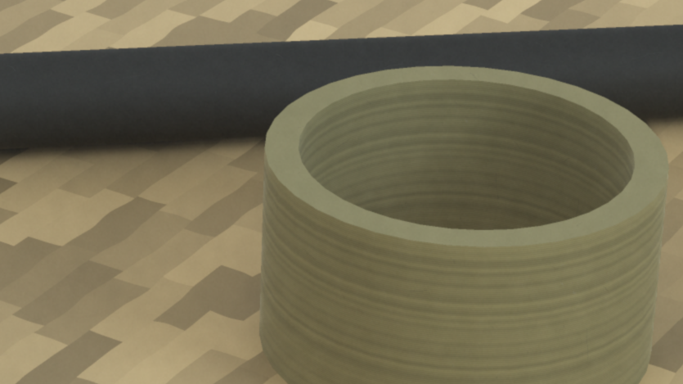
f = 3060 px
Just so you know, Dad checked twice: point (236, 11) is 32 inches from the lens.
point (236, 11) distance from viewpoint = 32 inches
